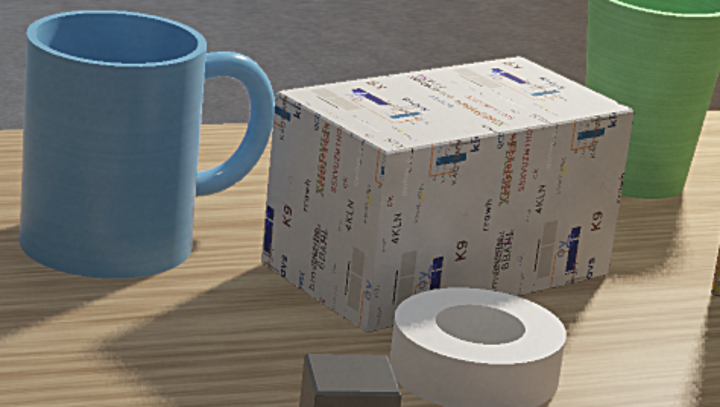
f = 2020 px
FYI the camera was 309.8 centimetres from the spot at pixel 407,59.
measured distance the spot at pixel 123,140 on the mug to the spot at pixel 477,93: 13.8 centimetres
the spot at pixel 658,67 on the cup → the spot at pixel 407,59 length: 224.5 centimetres
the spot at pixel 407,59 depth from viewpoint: 309.8 centimetres
